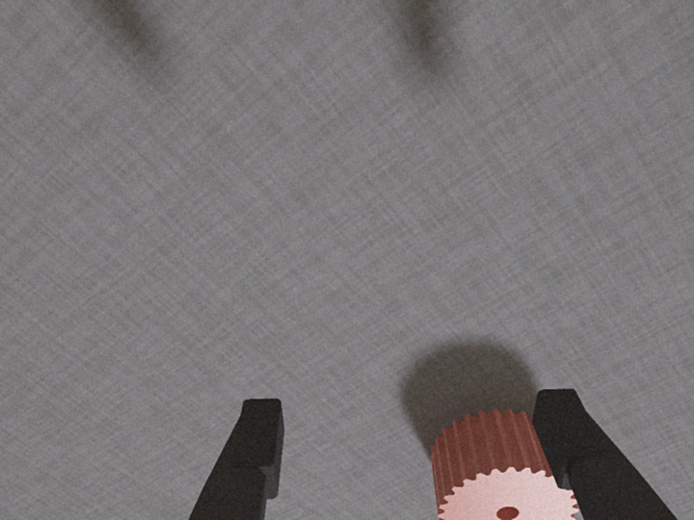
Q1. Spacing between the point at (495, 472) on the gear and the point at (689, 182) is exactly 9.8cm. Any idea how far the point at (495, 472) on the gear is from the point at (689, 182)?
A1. It comes to 9.8cm.

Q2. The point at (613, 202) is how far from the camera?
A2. The camera is 14.8cm from the point at (613, 202).

